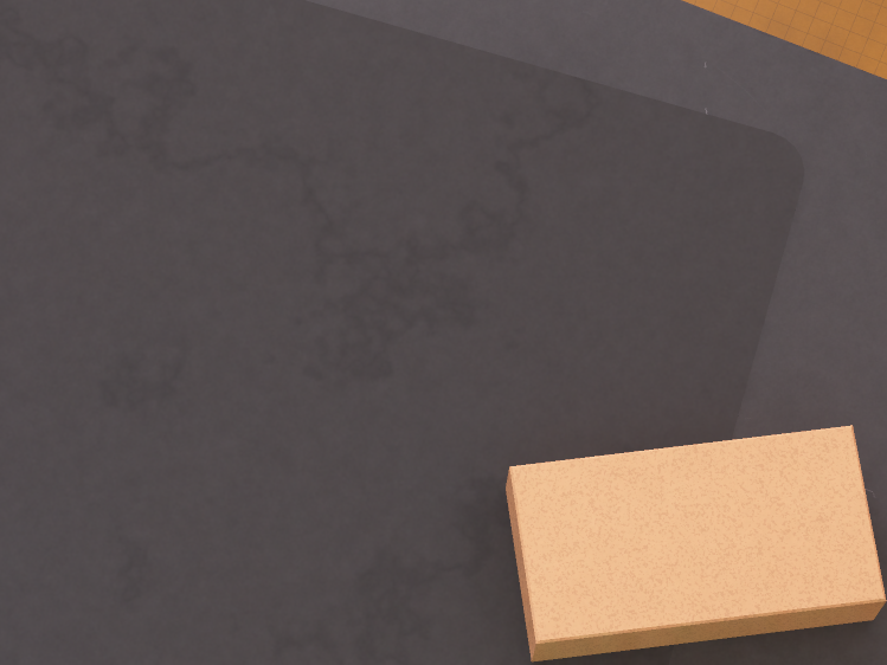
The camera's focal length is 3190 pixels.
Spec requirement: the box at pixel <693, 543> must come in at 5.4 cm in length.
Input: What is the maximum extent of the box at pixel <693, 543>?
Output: 11.9 cm end to end.
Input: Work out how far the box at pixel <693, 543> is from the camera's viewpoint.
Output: Somewhere near 106.7 cm.
